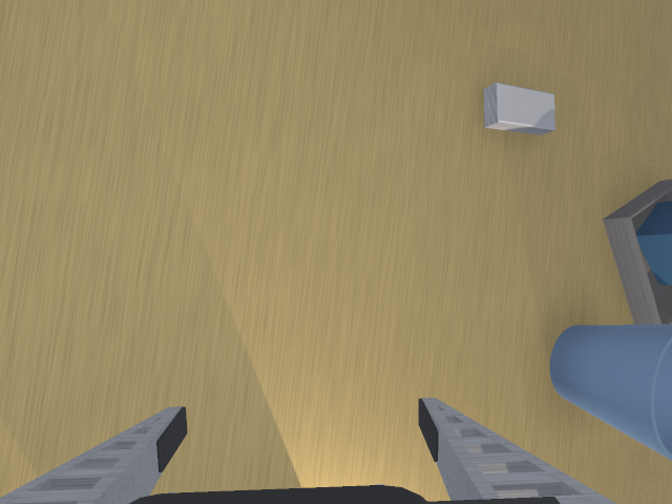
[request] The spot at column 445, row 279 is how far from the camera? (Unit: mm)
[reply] 266 mm.
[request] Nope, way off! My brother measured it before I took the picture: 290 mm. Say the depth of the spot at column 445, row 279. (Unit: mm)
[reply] 290 mm.
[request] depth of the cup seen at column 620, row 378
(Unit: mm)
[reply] 273 mm.
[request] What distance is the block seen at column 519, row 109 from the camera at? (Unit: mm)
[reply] 300 mm.
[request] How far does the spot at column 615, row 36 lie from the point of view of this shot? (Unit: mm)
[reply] 374 mm.
